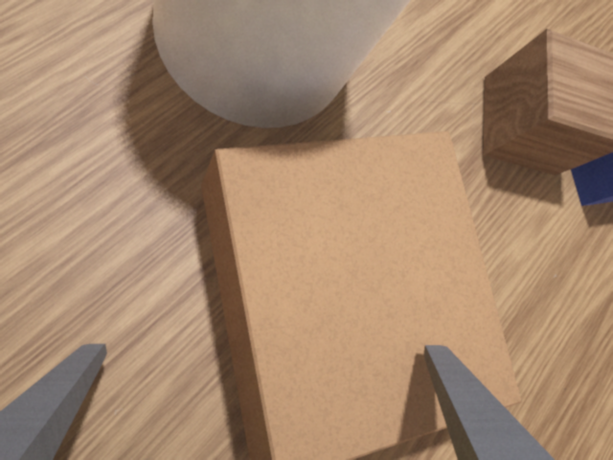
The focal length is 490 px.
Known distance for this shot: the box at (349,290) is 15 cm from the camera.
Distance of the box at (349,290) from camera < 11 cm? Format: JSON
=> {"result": false}
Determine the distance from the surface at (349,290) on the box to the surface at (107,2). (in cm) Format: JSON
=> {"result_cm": 14}
